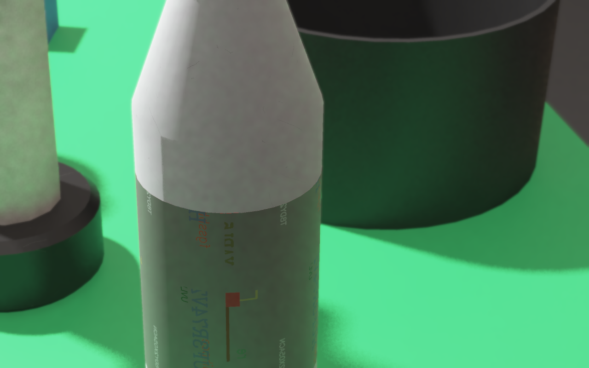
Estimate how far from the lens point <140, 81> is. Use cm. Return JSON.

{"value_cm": 41.8}

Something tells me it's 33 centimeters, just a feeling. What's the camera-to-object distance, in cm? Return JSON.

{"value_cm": 41.8}

